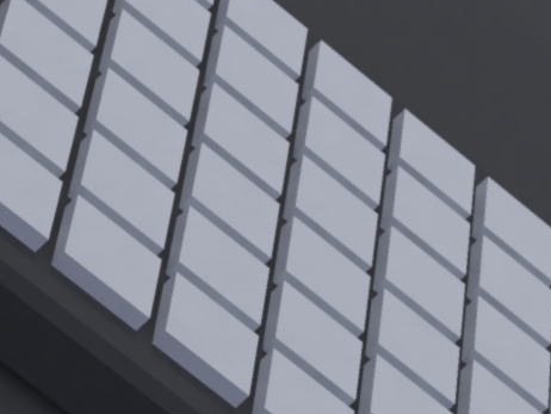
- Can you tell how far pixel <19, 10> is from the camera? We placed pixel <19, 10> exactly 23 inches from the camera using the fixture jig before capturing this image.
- 23 inches
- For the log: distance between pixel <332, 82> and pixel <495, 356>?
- about 2 inches
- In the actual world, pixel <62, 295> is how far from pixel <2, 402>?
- about 0.6 inches
